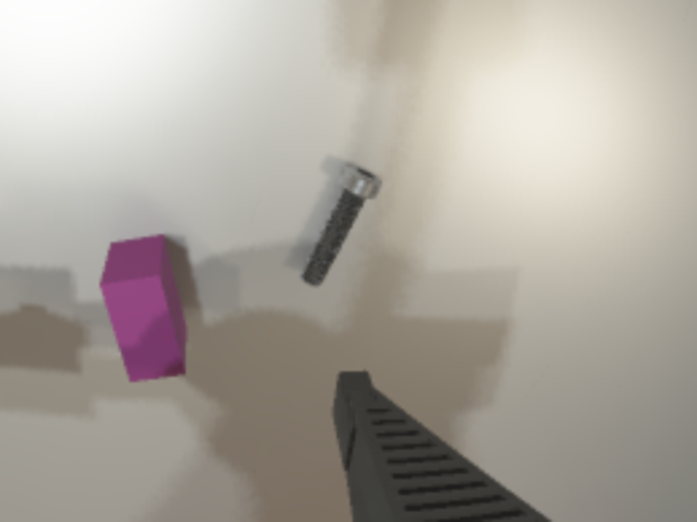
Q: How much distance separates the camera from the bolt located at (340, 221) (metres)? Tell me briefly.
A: Relative to the camera, the bolt located at (340, 221) sits at a depth of 0.203 m.
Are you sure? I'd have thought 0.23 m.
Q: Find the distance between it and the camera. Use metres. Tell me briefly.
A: The z-distance from the camera to the bolt located at (340, 221) is 0.203 m.
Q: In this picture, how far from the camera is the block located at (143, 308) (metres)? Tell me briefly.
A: The range from the camera to the block located at (143, 308) is 0.184 m.
